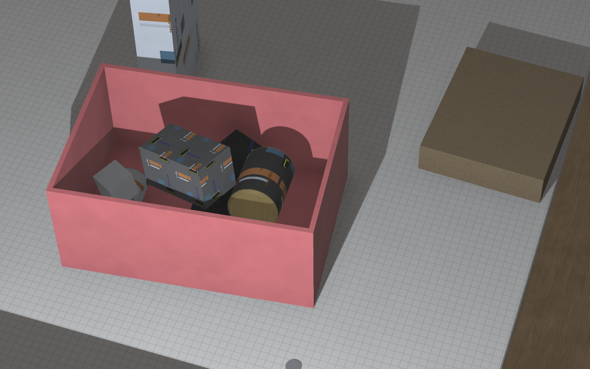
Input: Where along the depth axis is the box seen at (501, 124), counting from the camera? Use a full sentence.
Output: The box seen at (501, 124) sits 2.3 meters from the camera.
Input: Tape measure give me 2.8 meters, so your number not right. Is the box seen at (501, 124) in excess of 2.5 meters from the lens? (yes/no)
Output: Yes
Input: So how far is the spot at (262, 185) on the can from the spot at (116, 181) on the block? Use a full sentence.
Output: From the spot at (262, 185) on the can to the spot at (116, 181) on the block it is 0.3 meters.
